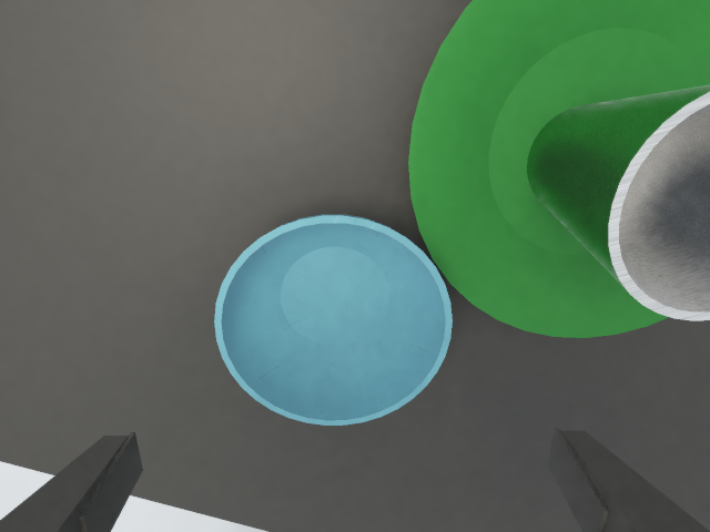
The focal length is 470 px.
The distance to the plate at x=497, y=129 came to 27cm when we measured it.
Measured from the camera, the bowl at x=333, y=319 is 31.2cm away.
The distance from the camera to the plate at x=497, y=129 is 27cm.
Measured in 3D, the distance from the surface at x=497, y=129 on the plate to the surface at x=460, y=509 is 30.4cm.
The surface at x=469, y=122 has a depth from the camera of 26.1cm.
